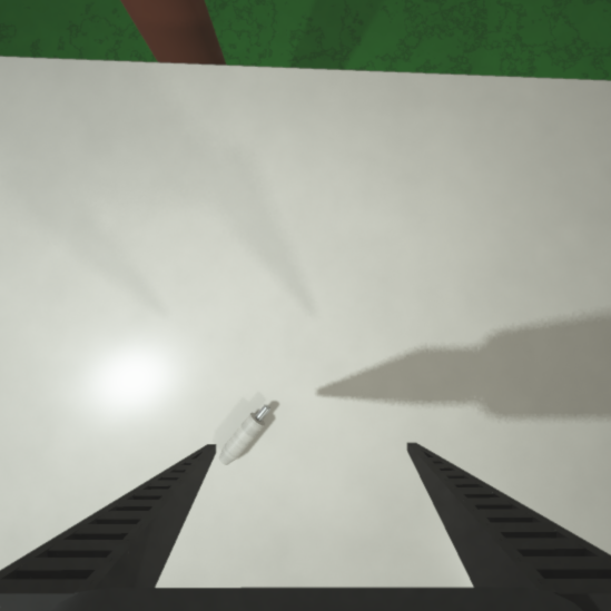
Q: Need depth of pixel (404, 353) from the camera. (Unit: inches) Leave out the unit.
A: 8.5
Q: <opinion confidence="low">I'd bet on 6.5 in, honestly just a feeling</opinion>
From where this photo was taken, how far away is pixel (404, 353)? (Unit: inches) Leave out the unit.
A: 8.5
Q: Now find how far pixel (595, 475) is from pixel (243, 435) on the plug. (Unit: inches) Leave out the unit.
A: 9.4
